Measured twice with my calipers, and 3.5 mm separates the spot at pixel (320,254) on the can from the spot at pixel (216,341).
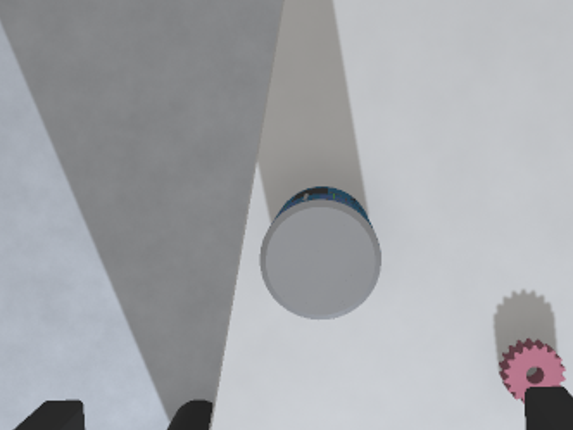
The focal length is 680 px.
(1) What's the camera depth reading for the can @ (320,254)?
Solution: about 408 mm
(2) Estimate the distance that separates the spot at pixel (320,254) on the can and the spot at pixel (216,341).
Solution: That 3.5 mm doesn't fit this picture. I'd estimate 784 mm.
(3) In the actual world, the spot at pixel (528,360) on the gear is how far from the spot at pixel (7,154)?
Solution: about 926 mm
